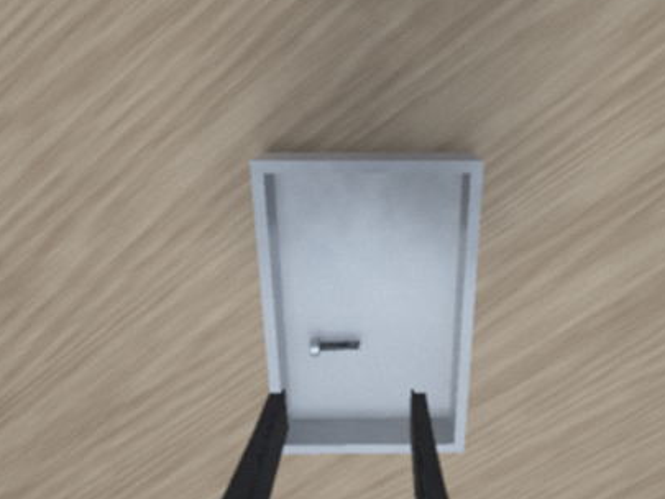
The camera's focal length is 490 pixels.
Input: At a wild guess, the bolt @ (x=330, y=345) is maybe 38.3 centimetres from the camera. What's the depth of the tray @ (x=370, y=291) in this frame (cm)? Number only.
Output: 23.8
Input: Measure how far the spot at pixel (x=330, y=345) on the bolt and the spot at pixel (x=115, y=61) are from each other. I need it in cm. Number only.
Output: 15.6
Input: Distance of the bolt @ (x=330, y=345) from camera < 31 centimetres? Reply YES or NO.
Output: YES
